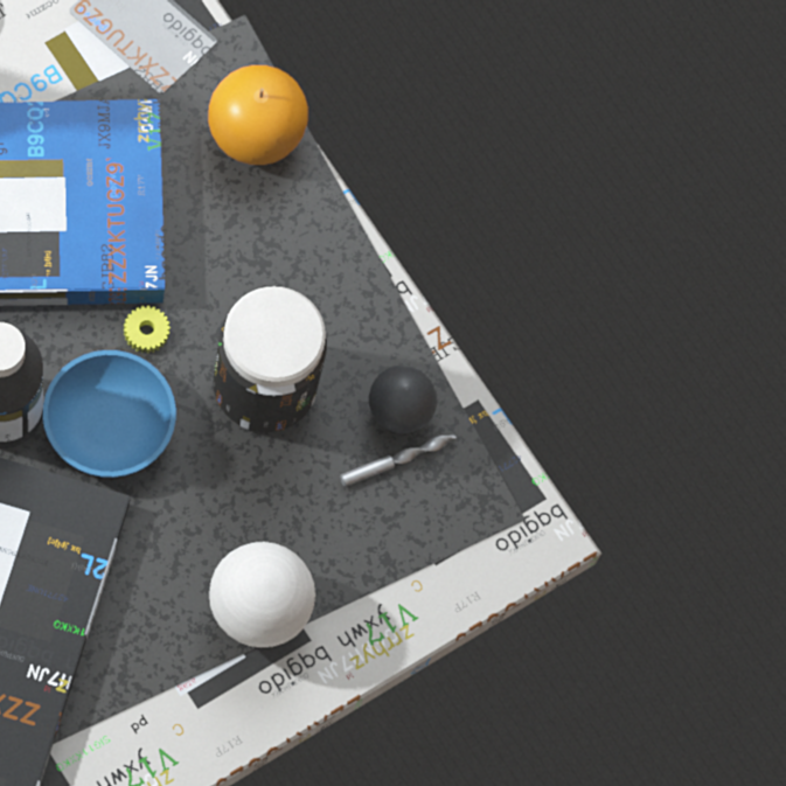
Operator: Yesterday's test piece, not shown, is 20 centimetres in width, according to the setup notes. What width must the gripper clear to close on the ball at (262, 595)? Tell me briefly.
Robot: The width across the ball at (262, 595) works out to 6 centimetres.
